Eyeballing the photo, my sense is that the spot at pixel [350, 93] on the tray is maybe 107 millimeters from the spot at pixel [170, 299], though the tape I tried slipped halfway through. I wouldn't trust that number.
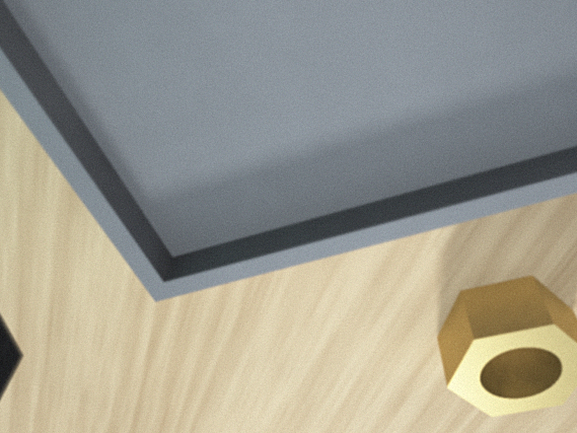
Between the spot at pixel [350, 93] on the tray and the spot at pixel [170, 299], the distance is 91 millimeters.
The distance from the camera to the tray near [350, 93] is 131 millimeters.
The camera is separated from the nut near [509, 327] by 154 millimeters.
